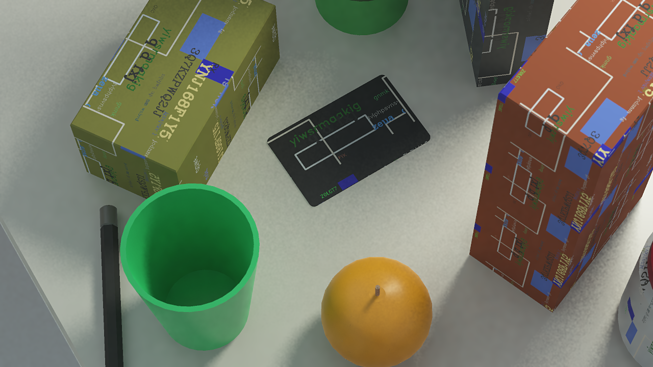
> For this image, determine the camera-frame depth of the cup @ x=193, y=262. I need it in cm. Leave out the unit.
88.4
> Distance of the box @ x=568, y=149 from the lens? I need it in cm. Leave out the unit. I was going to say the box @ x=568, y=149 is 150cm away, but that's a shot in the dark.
71.6
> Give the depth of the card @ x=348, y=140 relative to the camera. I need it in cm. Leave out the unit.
93.1
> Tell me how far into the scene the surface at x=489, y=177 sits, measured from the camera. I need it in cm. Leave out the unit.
79.8
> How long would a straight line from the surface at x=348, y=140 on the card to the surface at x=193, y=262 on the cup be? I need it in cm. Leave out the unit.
12.4
